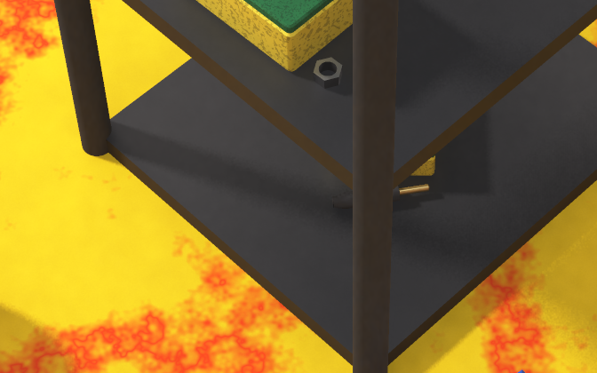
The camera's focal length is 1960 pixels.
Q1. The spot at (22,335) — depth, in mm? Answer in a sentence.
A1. That's 1089 mm.

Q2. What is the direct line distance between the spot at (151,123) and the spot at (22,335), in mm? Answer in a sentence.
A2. The distance is about 151 mm.

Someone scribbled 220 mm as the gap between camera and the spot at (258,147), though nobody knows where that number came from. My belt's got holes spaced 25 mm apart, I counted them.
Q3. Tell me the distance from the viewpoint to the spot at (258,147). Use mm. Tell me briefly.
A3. Maybe 1142 mm.

